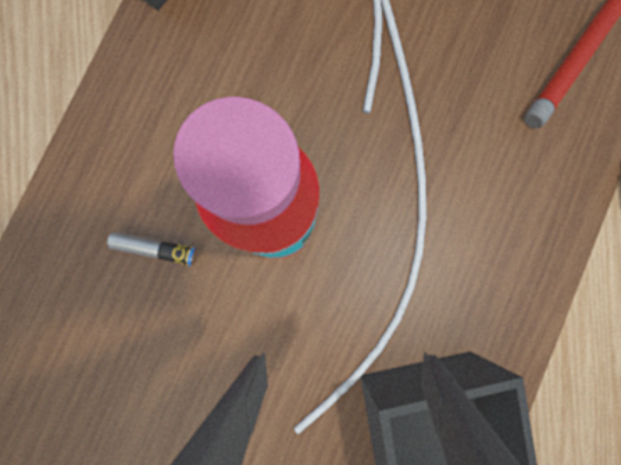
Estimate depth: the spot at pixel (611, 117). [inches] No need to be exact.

9 in

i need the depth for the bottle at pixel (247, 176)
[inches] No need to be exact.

3 in

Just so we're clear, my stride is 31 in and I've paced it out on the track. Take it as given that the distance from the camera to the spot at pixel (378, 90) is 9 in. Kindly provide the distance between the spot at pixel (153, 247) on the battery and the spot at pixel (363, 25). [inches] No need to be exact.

8 in

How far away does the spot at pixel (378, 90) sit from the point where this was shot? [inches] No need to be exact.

9 in

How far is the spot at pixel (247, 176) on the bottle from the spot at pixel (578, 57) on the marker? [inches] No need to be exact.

10 in

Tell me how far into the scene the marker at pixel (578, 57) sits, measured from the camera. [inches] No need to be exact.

9 in

